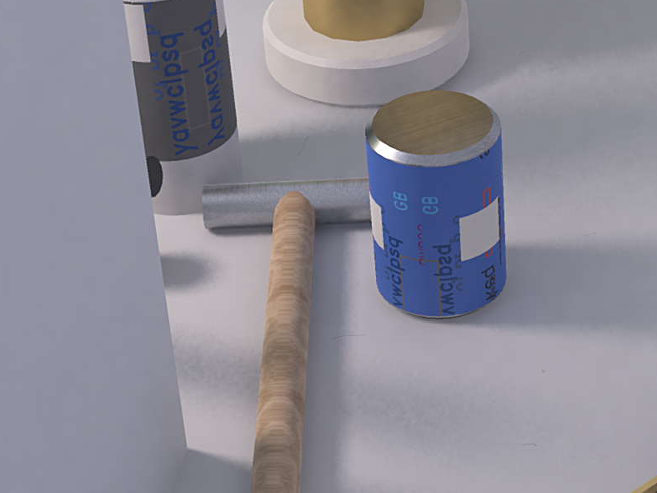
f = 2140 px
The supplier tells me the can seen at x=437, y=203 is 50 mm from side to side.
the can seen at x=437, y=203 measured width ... 50 mm
